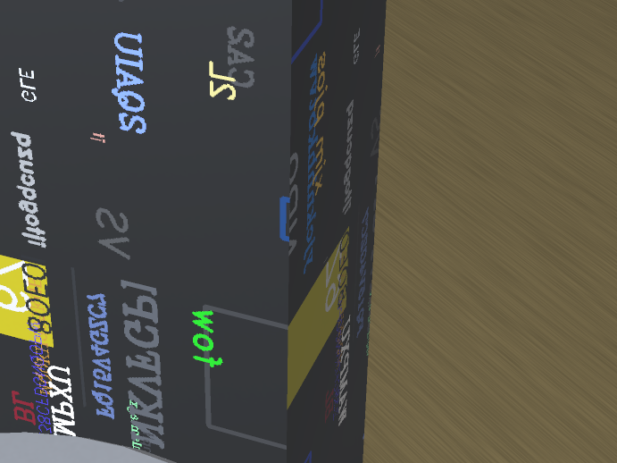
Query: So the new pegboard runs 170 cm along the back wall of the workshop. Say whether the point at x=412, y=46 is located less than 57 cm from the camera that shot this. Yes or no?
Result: yes
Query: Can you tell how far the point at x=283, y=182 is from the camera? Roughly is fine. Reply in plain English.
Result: I'd estimate 22 cm.
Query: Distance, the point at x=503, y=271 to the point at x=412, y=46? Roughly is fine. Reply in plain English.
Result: Estimated: 11 cm.
